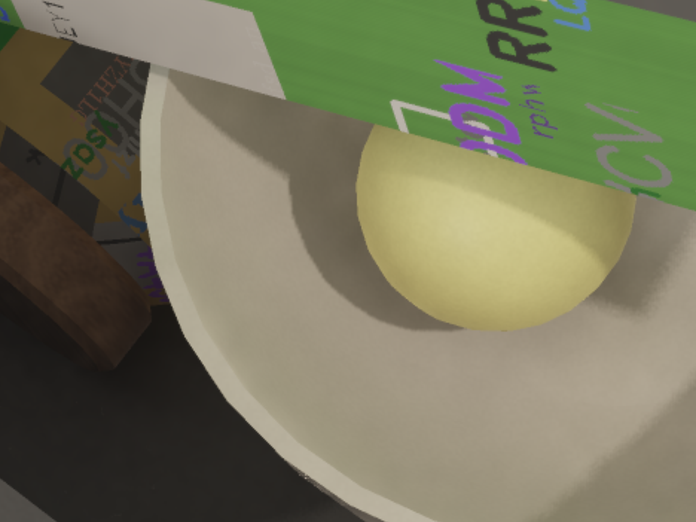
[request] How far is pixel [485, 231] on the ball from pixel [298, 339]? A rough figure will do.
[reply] 4 cm.
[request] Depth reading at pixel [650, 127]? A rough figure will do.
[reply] 38 cm.
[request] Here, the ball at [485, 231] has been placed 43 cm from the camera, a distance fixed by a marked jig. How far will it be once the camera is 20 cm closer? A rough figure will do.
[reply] 23 cm.
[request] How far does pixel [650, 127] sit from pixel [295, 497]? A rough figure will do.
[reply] 18 cm.
